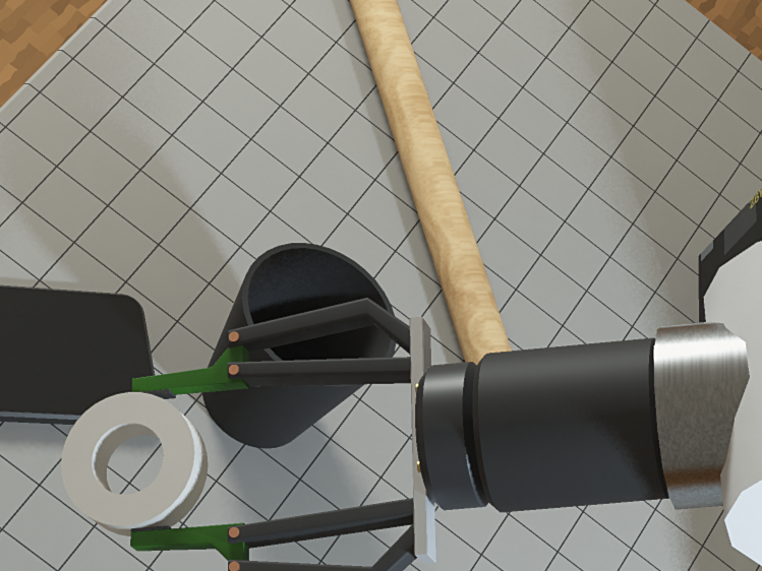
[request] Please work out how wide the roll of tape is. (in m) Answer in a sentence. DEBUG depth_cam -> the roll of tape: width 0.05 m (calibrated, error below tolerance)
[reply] For the roll of tape, the width is 0.05 m.
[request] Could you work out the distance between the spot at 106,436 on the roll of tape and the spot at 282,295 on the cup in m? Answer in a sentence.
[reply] Between the spot at 106,436 on the roll of tape and the spot at 282,295 on the cup, the distance is 0.14 m.
